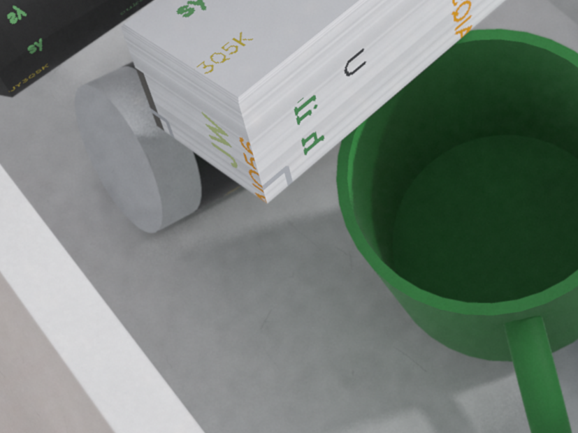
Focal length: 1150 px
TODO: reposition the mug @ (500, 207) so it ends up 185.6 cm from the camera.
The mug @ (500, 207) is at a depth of 37 cm.
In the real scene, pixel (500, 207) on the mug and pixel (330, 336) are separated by 6.8 cm, point to point.
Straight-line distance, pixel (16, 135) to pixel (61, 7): 14.7 cm.
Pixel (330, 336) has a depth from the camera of 37.4 cm.
